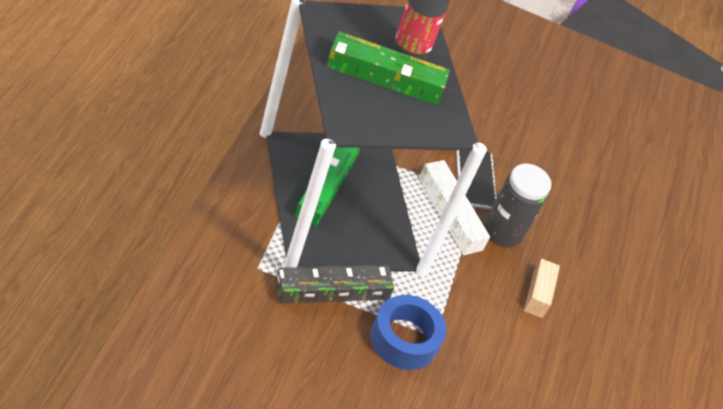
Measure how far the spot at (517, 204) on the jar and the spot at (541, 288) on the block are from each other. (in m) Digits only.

0.15

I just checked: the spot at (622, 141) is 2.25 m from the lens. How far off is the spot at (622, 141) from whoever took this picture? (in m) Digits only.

2.25

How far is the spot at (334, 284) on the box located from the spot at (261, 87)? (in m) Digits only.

1.47

